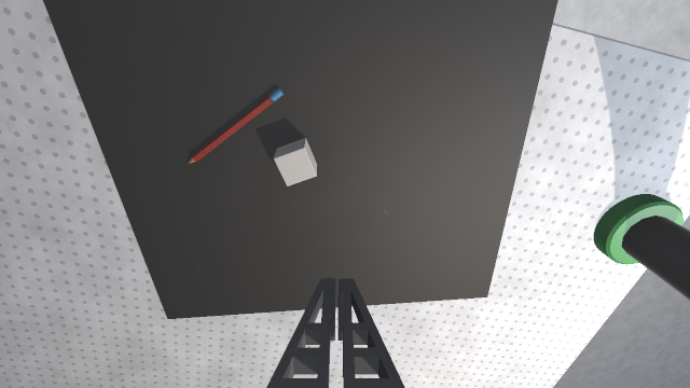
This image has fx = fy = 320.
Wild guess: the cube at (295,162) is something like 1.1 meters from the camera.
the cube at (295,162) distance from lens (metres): 0.3
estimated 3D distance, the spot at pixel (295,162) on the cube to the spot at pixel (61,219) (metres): 0.27
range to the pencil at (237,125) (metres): 0.3
